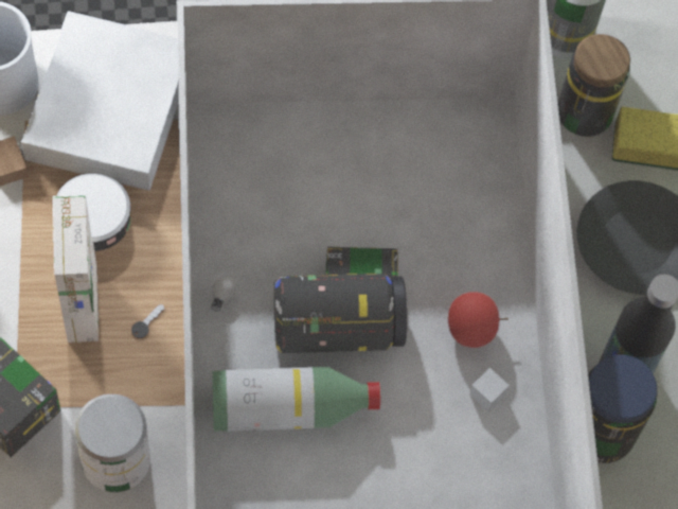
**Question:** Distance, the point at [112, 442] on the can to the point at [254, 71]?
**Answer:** 0.48 metres

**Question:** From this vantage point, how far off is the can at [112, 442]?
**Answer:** 2.03 metres

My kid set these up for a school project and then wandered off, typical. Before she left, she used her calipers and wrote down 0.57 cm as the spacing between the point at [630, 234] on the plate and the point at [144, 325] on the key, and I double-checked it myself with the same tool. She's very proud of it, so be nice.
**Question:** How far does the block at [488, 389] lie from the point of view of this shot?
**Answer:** 2.16 metres

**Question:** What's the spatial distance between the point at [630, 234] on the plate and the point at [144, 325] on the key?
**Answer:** It looks closer to 0.57 metres, so I'd double-check that 0.57 cm.

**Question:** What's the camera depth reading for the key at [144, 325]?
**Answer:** 2.2 metres

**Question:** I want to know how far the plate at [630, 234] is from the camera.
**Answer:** 2.28 metres

